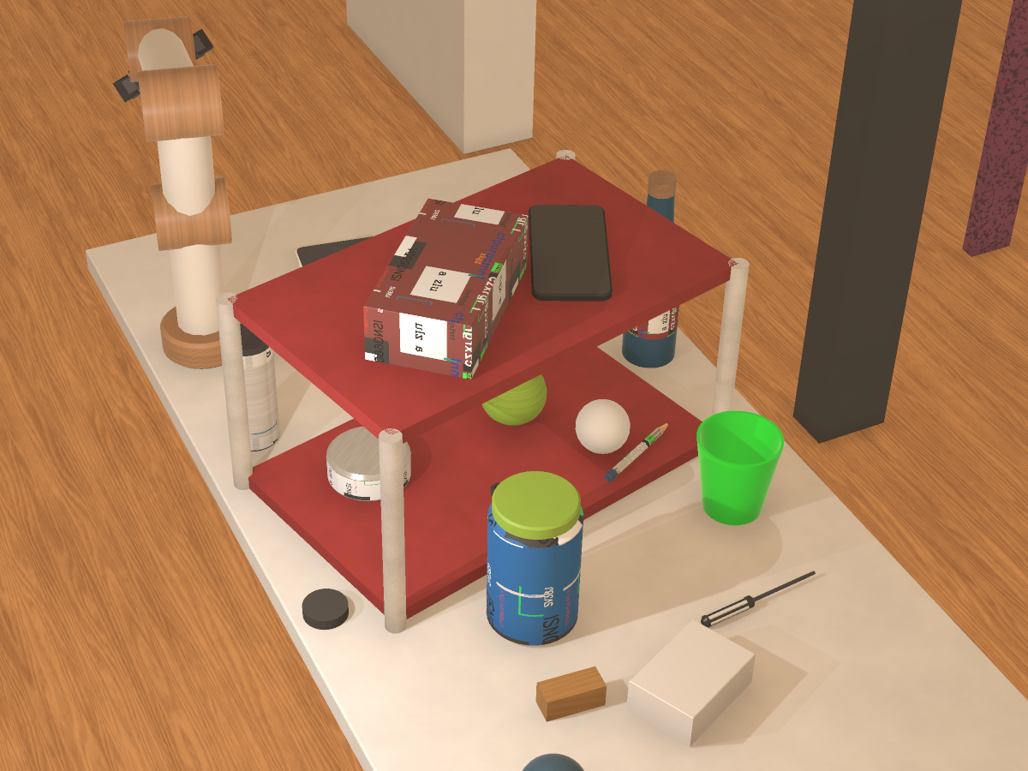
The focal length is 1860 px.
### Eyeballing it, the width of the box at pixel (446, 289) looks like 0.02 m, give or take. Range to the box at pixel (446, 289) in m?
1.68 metres

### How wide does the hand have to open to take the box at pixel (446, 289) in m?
0.11 metres

